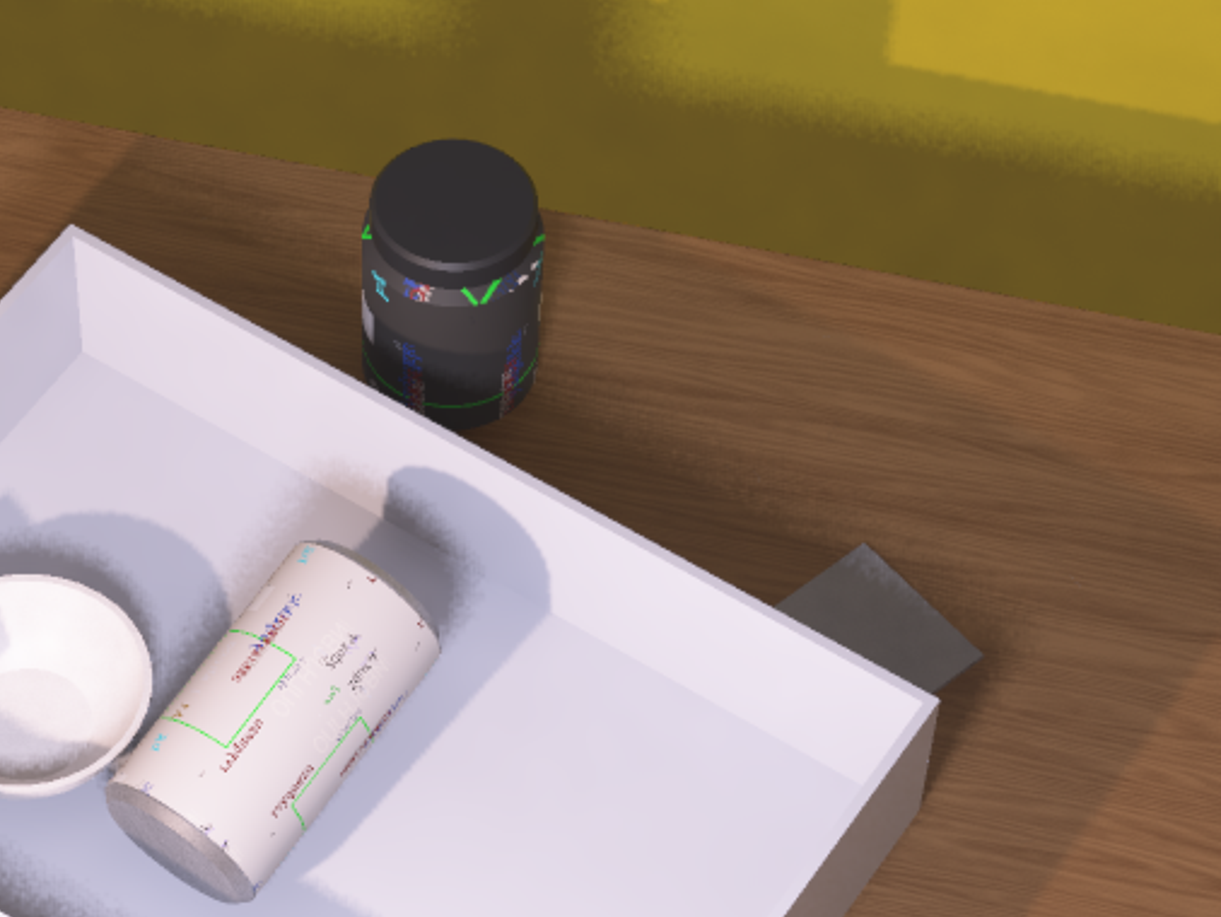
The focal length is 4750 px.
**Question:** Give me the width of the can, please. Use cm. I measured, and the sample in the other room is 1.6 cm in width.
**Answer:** Approx. 6 cm.

